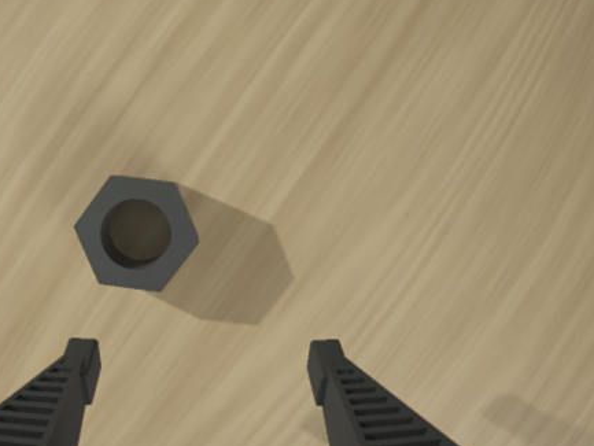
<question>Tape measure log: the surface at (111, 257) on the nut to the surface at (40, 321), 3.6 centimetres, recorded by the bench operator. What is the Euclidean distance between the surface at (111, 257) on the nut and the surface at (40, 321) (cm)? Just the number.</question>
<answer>3.6</answer>
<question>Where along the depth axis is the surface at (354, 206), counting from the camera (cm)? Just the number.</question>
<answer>15.8</answer>
